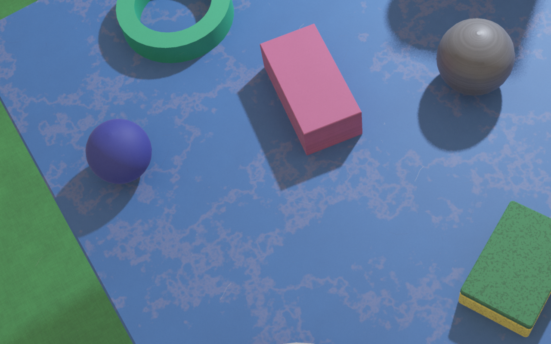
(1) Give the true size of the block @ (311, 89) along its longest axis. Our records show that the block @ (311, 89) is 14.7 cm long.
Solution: The answer is 14.7 cm.
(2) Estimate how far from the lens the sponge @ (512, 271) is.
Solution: That's 87.7 cm.
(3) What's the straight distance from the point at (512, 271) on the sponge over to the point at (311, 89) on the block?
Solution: I get 30.1 cm.
